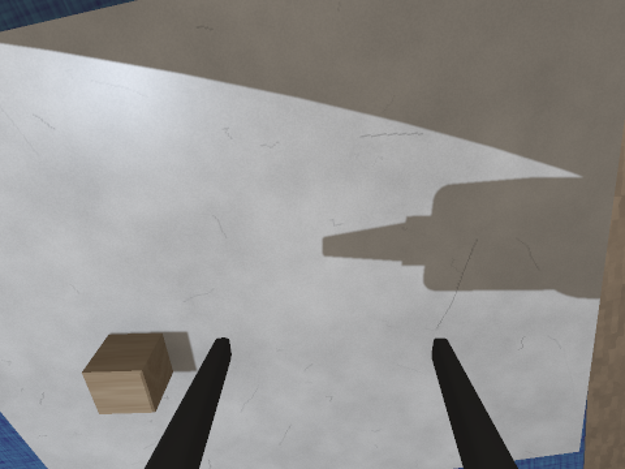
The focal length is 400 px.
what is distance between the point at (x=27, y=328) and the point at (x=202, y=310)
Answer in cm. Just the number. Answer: 9.2
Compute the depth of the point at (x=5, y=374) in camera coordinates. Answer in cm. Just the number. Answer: 23
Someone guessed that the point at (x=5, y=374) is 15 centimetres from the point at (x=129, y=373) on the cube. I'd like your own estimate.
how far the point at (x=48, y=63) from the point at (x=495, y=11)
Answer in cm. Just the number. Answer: 16.6
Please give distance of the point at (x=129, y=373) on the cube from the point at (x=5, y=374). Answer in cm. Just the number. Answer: 9.5
